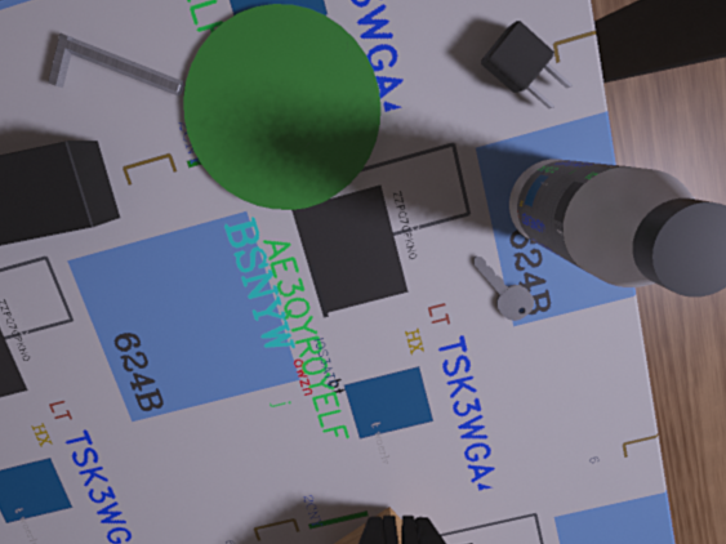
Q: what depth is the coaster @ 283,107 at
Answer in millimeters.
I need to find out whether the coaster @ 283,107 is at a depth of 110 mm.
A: Roughly 288 mm.
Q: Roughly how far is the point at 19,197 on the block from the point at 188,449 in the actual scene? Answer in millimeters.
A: Roughly 172 mm.
